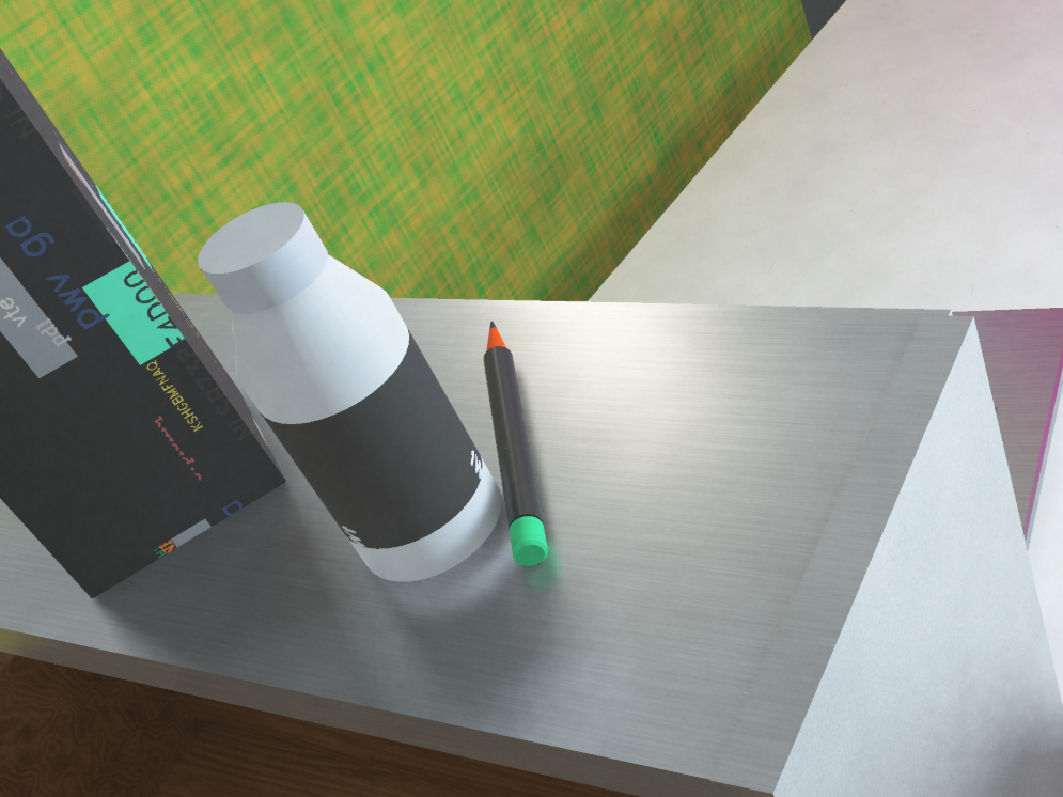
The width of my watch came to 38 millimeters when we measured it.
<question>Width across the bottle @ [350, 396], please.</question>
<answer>45 millimeters</answer>
